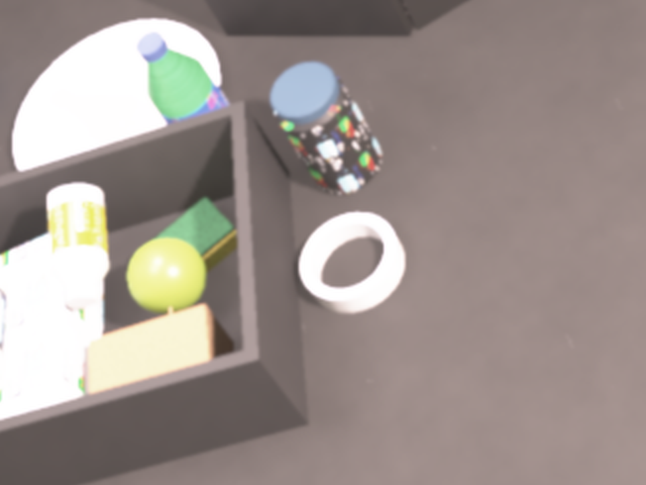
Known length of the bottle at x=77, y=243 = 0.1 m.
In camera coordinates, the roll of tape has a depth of 1.4 m.
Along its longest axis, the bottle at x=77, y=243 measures 0.1 m.
